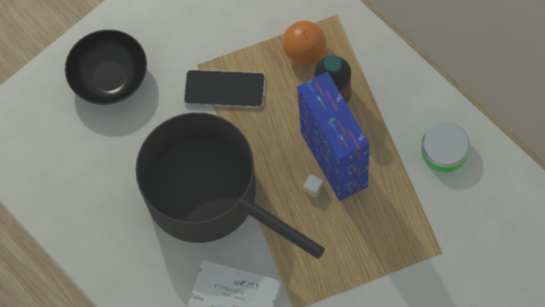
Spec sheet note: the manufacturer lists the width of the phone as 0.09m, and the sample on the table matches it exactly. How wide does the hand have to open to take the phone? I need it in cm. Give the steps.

Physical size ≈ 9.0 cm (as stated)
There's nothing to calculate: the width is 9.0 cm.
